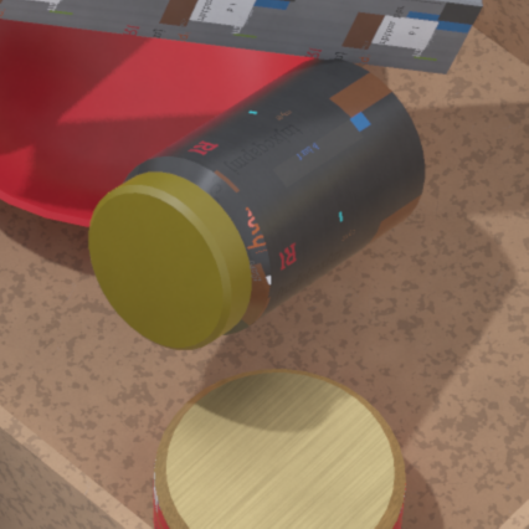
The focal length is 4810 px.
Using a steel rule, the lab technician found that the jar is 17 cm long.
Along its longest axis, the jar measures 17 cm.
